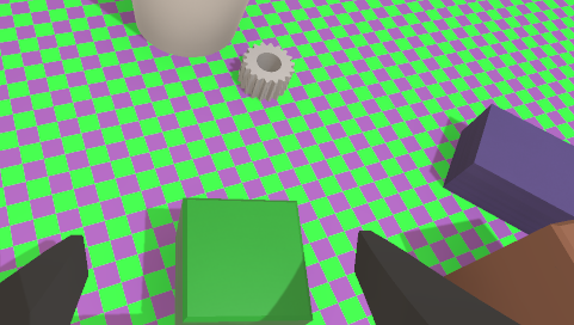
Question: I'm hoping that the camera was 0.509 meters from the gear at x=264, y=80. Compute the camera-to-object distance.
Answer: The depth of the gear at x=264, y=80 is 0.224 meters.

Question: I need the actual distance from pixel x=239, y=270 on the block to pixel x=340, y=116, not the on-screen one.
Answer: The distance from pixel x=239, y=270 on the block to pixel x=340, y=116 is 0.122 meters.

